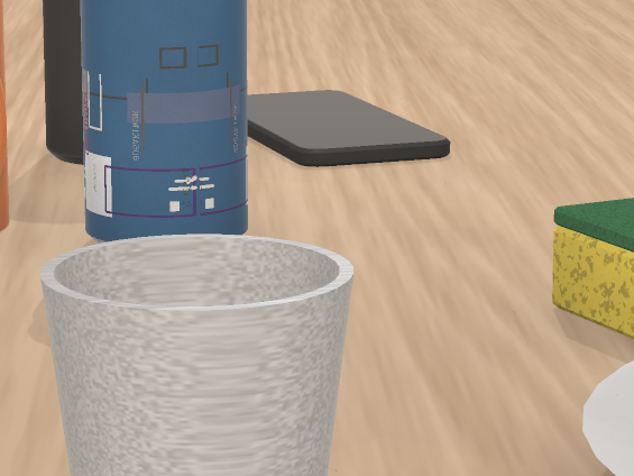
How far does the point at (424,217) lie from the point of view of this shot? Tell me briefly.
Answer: The distance between the lens and the point at (424,217) is 0.916 m.
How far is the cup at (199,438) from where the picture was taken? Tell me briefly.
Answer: In camera coordinates, the cup at (199,438) has a depth of 0.461 m.
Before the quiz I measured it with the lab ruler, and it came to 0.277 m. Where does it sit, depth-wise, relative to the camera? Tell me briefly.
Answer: In camera coordinates, the cup at (199,438) has a depth of 0.277 m.
